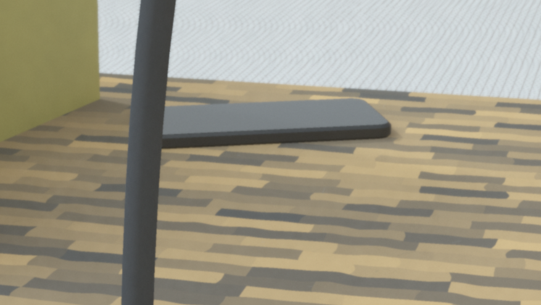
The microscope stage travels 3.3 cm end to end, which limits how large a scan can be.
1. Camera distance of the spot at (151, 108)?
39.4 cm
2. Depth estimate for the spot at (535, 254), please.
72.8 cm
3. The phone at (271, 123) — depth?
91.7 cm
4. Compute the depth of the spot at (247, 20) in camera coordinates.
462.6 cm
